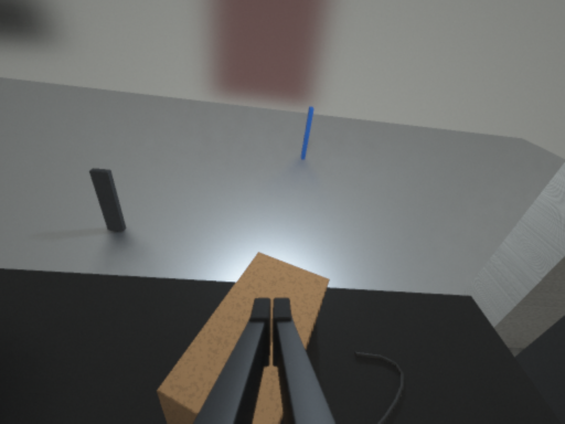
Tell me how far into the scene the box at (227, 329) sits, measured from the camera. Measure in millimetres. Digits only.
253
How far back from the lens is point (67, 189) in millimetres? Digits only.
2034
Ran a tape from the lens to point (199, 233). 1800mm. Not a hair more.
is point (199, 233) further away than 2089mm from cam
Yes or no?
No.
